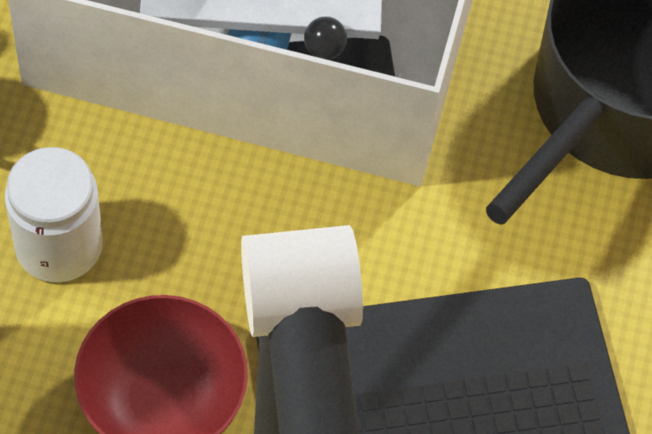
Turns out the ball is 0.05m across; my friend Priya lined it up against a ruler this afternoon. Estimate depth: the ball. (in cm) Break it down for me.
Physical size = 5.0 cm (as stated)
Edges: (304, 37), (346, 37)
Size in pixels = 346 - 304 = 42 px
Focal length: about 1930 px
Depth = focal length * physical size / size in pixels = 1930 * 5.0 / 42 = 229.8 cm
